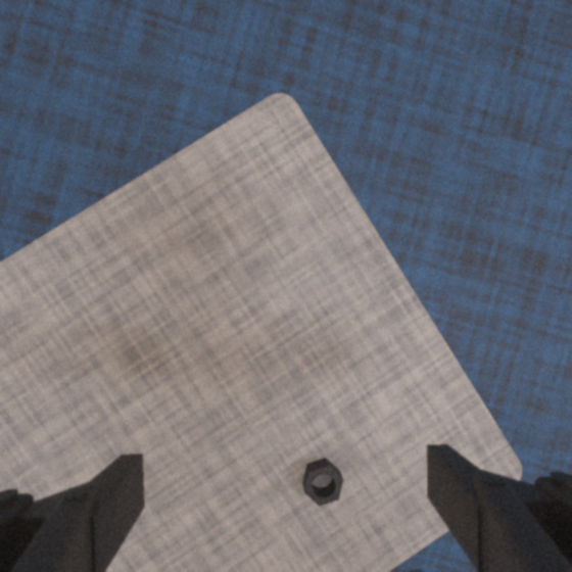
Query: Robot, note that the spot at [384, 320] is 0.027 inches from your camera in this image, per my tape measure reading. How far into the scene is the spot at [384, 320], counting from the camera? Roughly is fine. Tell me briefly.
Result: That 0.027 inches doesn't fit this picture. I'd estimate 8 inches.
